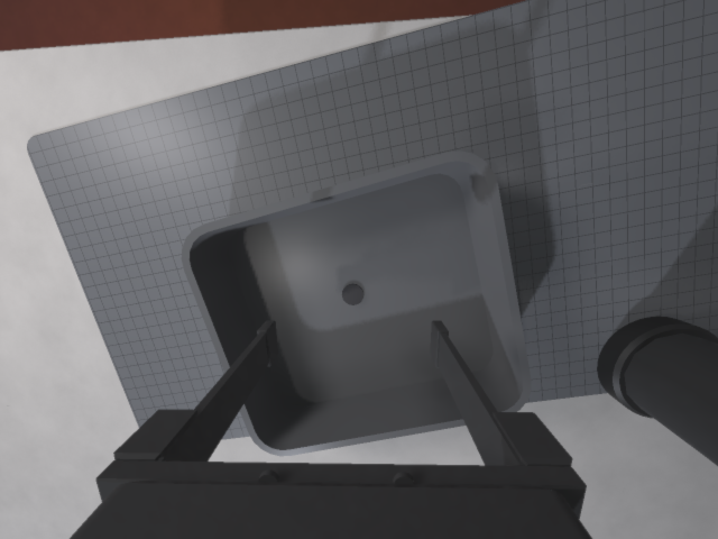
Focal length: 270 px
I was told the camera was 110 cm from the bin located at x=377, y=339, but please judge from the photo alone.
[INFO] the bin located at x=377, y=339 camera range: 25.6 cm.
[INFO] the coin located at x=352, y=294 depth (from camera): 24.7 cm.
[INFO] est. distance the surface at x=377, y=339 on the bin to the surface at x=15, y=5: 155.9 cm.
